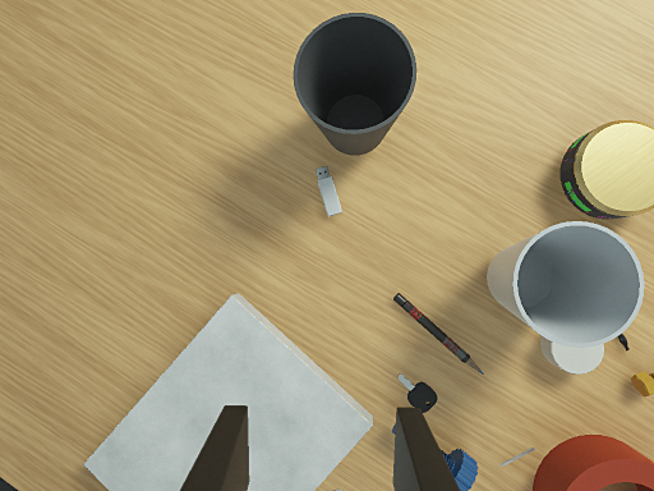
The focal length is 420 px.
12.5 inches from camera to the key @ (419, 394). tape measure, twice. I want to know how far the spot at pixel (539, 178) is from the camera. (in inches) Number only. 12.6
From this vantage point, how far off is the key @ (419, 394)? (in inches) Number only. 12.5
